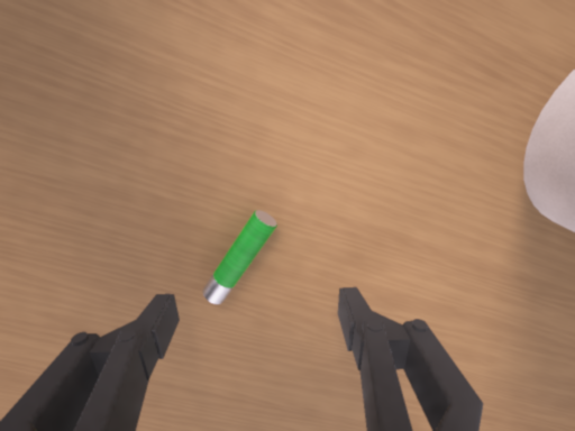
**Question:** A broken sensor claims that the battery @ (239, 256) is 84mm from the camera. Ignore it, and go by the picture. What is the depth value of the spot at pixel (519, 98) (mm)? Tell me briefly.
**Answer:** About 99mm.

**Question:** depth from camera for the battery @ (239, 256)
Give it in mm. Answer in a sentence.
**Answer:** I'd say 111mm.

